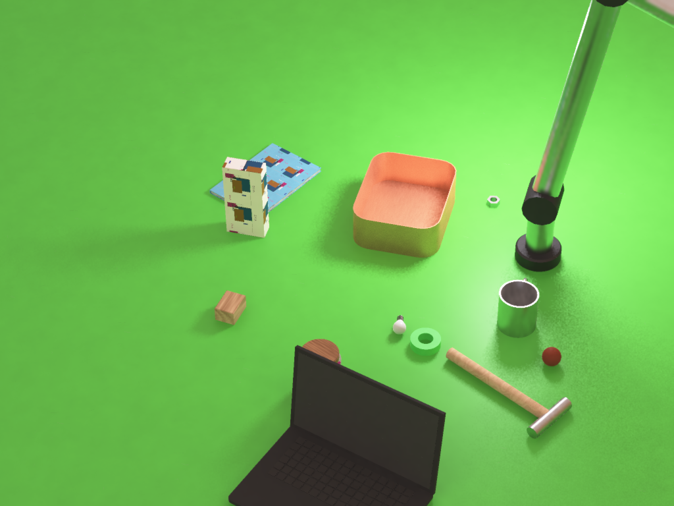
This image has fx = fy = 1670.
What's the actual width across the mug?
0.3 feet.
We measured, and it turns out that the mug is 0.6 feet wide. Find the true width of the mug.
0.6 feet.
